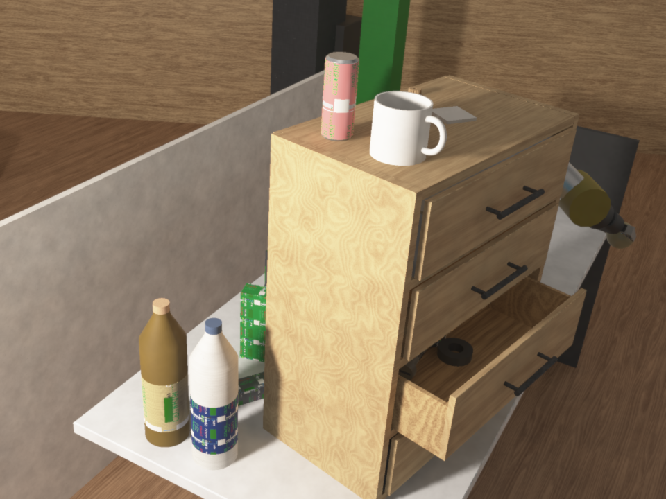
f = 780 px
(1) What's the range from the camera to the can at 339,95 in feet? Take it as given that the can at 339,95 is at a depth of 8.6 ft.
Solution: The camera is 8.6 ft from the can at 339,95.
